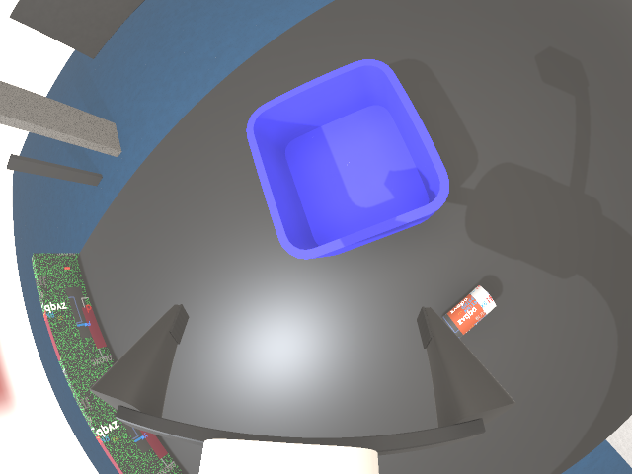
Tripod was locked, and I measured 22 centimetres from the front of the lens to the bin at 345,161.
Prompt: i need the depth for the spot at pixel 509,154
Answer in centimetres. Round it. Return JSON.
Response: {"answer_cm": 18}

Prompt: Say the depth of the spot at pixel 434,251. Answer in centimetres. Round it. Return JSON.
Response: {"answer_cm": 20}

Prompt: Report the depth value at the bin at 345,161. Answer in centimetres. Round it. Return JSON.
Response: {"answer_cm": 22}

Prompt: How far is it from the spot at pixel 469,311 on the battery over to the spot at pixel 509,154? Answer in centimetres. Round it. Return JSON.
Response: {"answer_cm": 13}

